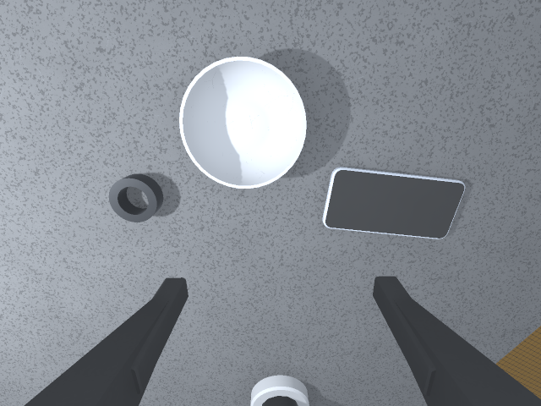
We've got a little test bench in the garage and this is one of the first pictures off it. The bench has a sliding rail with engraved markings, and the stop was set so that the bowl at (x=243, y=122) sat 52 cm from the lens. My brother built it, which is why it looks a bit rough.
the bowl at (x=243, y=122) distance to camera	52 cm.
